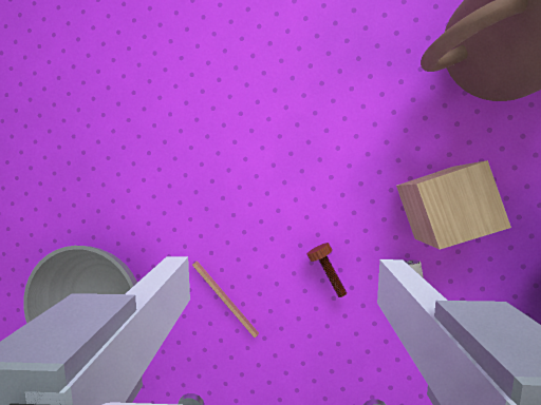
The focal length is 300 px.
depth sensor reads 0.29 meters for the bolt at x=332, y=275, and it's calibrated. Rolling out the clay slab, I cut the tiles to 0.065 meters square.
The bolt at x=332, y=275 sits 0.29 meters from the camera.
